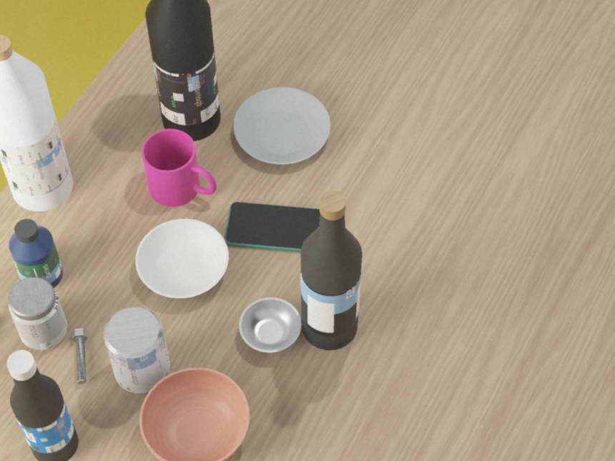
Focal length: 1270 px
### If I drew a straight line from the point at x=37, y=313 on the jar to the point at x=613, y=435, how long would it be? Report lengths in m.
0.75

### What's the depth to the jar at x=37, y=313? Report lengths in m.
1.62

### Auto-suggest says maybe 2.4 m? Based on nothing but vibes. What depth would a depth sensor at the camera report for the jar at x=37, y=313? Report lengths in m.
1.62

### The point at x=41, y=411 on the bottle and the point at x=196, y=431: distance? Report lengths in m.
0.22

